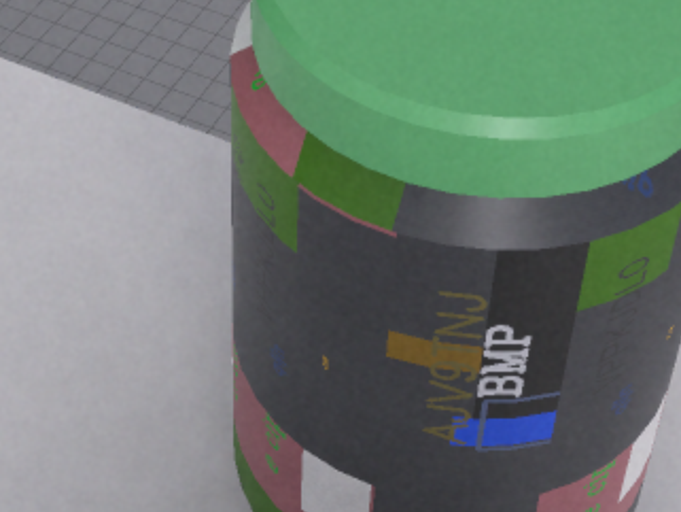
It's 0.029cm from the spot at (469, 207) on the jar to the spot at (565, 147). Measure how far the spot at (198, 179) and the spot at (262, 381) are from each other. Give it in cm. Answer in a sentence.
They're about 10.6cm apart.
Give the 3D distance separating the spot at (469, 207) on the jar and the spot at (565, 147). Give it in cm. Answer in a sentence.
That 0.029cm doesn't fit this picture. I'd estimate 1.7cm.
